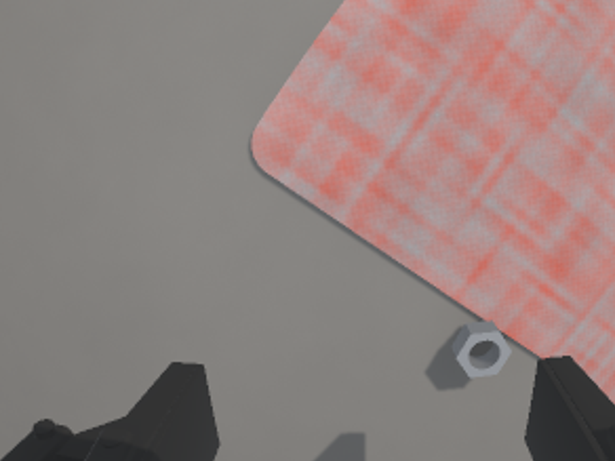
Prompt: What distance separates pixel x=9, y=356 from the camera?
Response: Somewhere near 17.3 cm.

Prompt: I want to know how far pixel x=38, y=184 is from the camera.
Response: Estimated at 15.2 cm.

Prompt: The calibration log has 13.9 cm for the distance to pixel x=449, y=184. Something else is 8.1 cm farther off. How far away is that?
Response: That would be 22 cm.

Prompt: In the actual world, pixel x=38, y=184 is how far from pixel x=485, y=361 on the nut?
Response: 16.4 cm

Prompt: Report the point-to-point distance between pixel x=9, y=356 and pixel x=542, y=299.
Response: It comes to 20.7 cm.

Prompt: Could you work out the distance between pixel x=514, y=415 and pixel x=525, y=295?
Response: 5 cm

